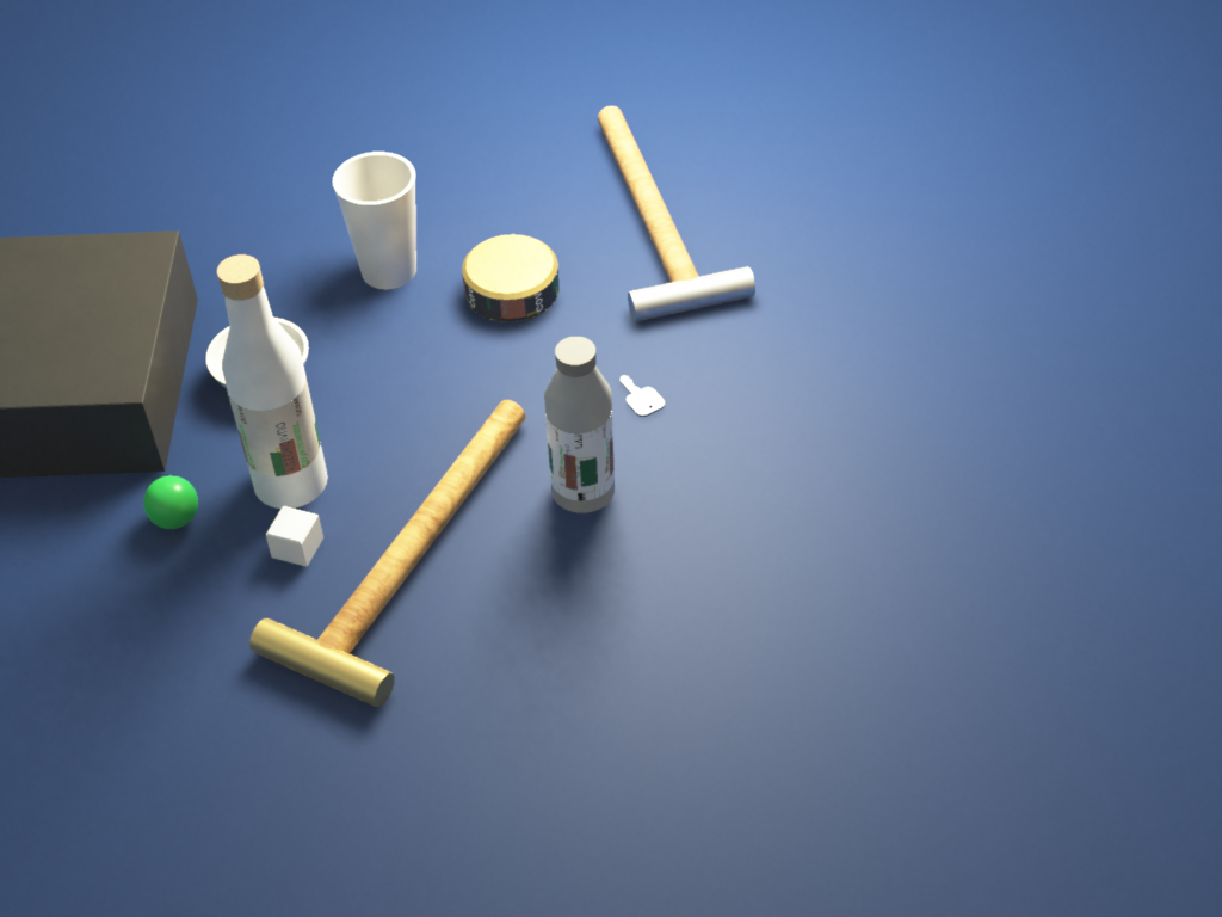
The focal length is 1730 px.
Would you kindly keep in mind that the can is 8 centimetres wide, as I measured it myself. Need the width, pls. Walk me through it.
Real size = 8.0 cm (given)
So the width is 8.0 cm.
